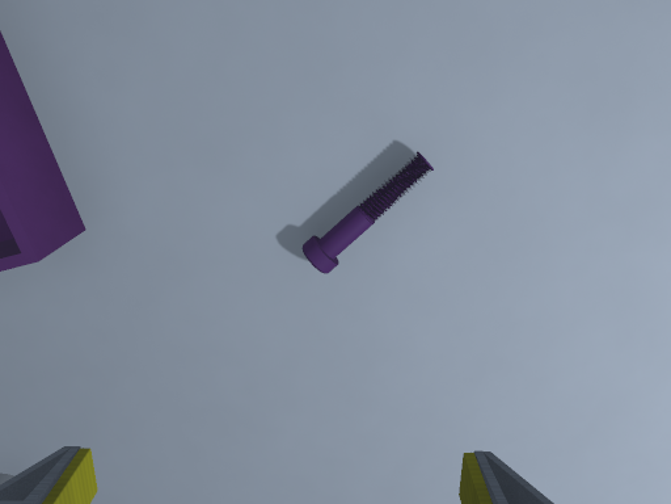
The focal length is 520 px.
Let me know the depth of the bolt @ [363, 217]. ~12.6 inches
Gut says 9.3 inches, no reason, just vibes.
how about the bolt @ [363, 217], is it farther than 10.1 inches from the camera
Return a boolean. True
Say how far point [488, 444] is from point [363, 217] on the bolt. ~8.5 inches
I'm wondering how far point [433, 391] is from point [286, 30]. ~10.5 inches
